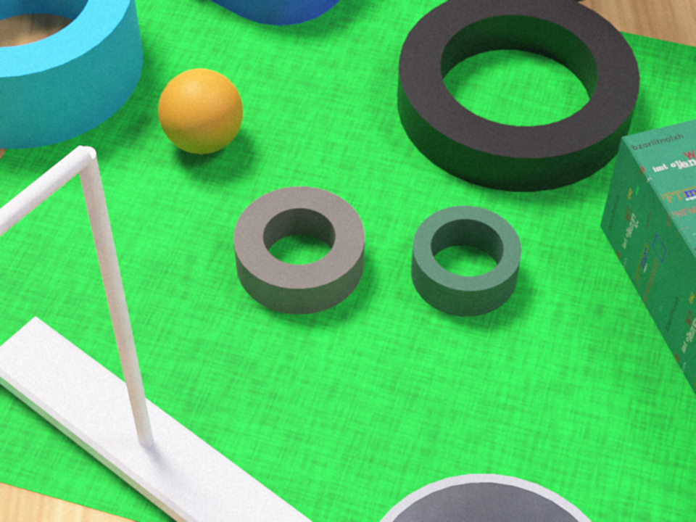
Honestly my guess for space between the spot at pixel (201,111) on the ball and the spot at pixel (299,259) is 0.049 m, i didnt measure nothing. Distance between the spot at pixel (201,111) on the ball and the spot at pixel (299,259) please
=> 0.082 m
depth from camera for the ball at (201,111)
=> 0.626 m
